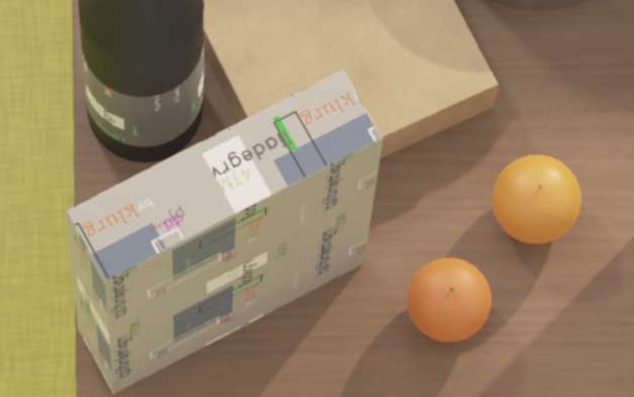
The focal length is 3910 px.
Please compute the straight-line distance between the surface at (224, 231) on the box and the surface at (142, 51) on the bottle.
My estimate is 0.16 m.
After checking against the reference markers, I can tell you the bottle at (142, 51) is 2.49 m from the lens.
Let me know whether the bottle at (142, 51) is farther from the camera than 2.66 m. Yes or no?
no
